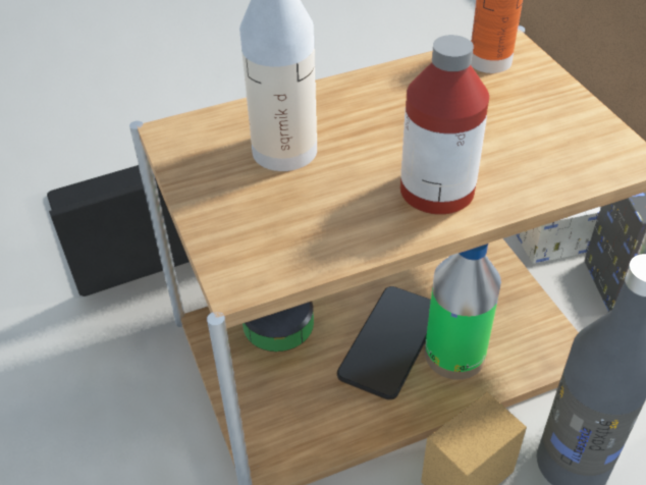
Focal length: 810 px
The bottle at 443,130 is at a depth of 0.622 m.
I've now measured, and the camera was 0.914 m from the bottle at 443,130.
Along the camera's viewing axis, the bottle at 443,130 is 0.914 m out.
